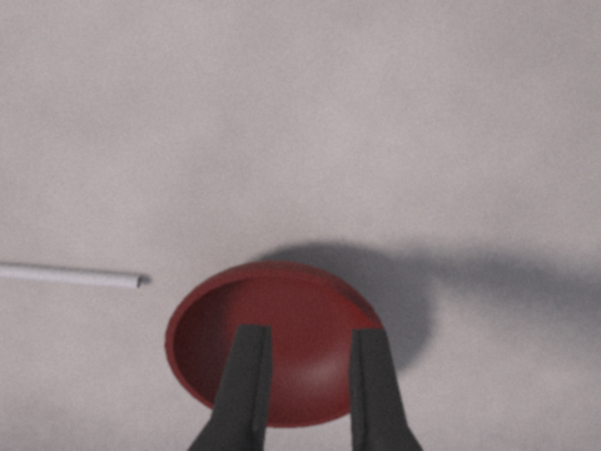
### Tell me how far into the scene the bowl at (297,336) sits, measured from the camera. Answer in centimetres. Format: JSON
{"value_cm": 19.9}

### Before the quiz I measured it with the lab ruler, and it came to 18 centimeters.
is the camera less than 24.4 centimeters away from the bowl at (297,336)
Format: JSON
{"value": true}

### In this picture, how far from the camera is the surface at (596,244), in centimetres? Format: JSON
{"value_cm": 15.6}

